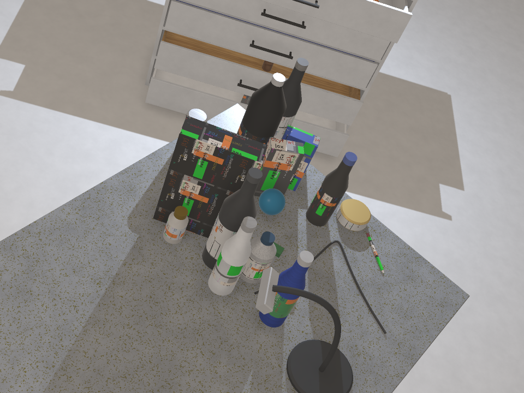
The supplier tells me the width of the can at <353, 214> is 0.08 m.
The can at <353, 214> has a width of 0.08 m.
